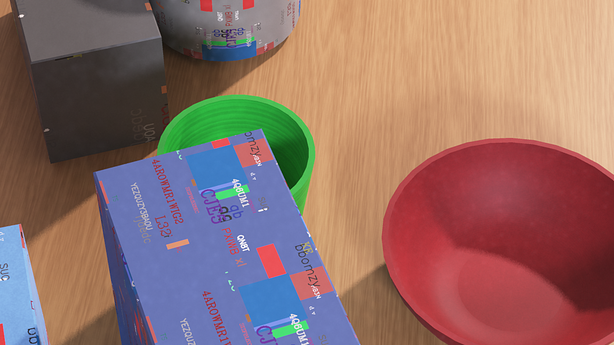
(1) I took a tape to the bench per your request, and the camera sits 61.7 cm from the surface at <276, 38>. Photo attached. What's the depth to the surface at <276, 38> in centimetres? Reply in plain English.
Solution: I'll go with the given 61.7 cm.
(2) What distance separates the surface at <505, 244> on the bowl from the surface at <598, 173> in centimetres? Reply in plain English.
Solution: 4.7 cm
